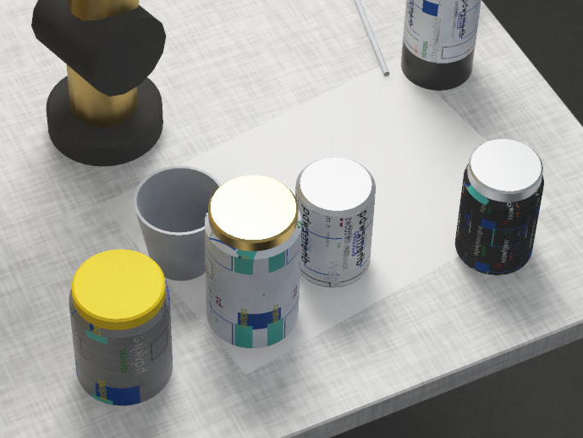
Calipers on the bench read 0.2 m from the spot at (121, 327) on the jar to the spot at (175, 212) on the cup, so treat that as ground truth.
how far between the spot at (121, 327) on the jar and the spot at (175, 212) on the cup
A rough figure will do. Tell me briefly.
From what you told me, 0.2 m.
